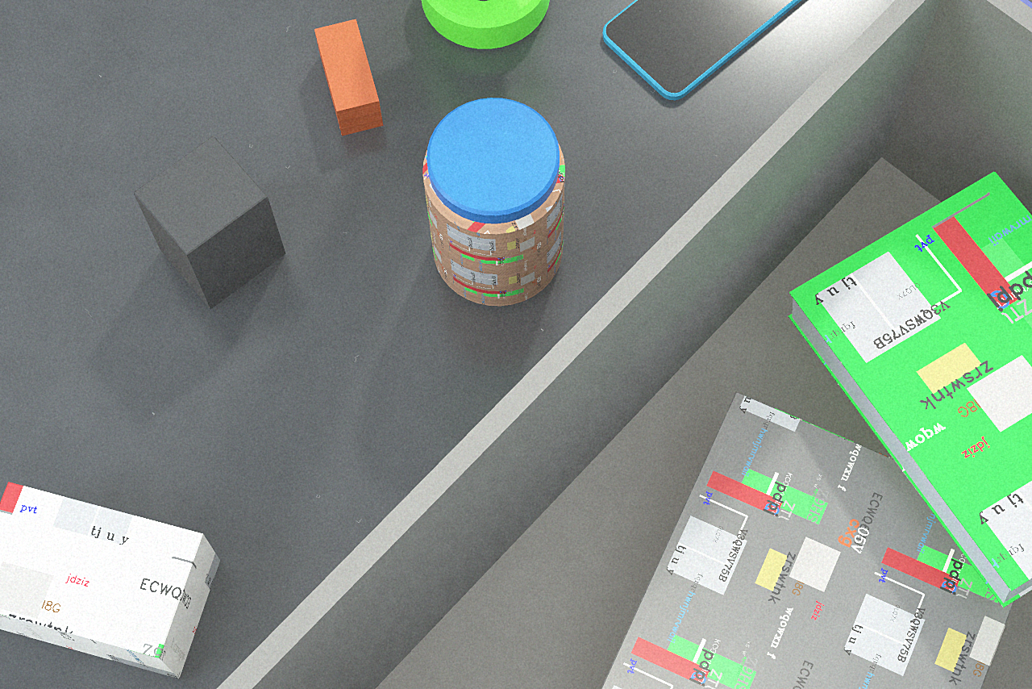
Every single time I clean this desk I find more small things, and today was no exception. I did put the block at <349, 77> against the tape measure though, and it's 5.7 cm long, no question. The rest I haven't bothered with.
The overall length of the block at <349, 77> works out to 5.7 cm.
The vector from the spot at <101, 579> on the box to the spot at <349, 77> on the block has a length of 28.7 cm.
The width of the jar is 6.3 cm.
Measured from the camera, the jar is 78.4 cm away.
